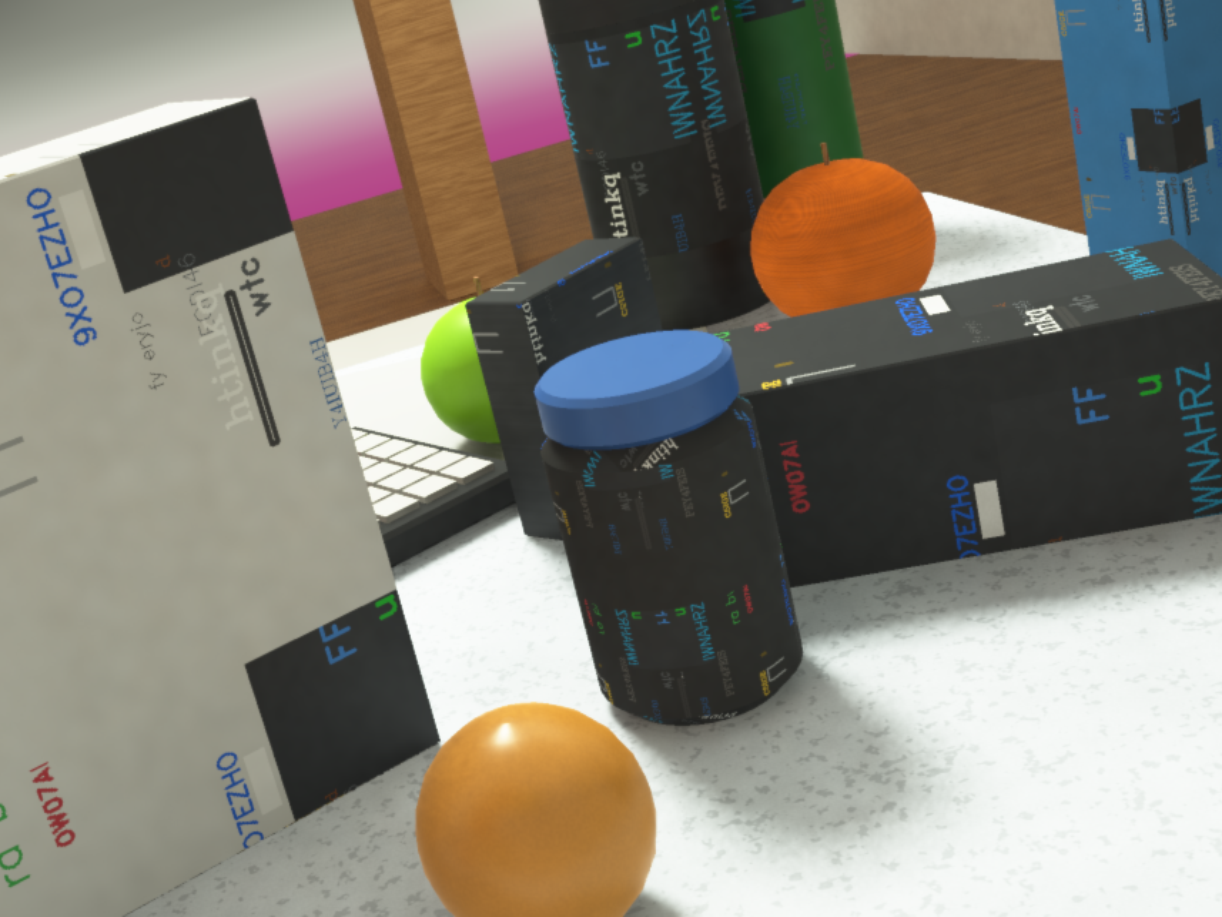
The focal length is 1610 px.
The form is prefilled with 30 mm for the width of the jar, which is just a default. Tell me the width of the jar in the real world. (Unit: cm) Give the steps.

Depth ≈ 44.8 cm
Edge pixels: (566, 555), (772, 504)
Size in the image = sqrt((772 - 566)^2 + (555 - 504)^2) = 212 px
True size = depth * size in the image / focal length = 44.8 * 212 / 1610 = 5.9 cm
